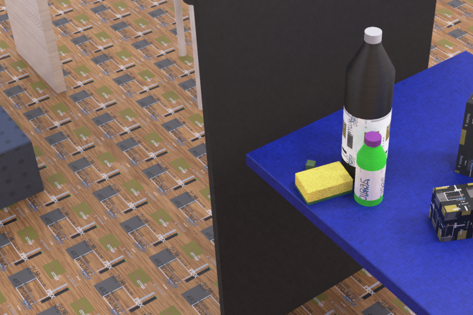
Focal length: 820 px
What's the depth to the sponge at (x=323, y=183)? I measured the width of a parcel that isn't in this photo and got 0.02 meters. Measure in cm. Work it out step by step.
True size ≈ 6.6 cm
Opposite edges: (319, 166), (328, 199)
Size in pixels = √((328 − 319)² + (199 − 166)²) = 34 px
Distance = focal length × true size / size in pixels = 820 × 6.6 / 34 = 159.2 cm
